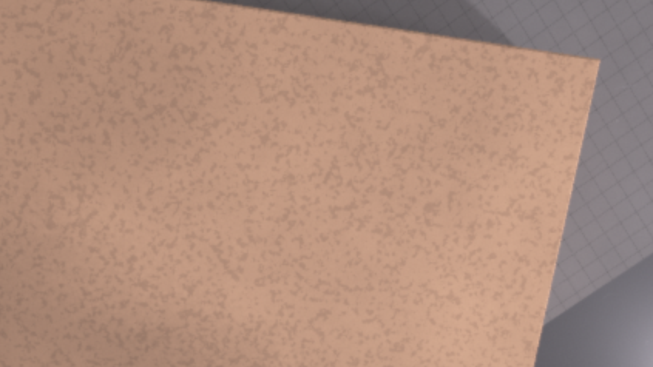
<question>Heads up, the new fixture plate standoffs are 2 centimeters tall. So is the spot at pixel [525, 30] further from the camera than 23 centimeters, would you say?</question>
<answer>yes</answer>
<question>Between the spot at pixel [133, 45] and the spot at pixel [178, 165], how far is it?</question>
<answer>Estimated: 4 centimeters.</answer>
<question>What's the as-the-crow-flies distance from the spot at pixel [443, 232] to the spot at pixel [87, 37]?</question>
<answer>They're about 14 centimeters apart.</answer>
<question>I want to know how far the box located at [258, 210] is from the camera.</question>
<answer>Close to 22 centimeters.</answer>
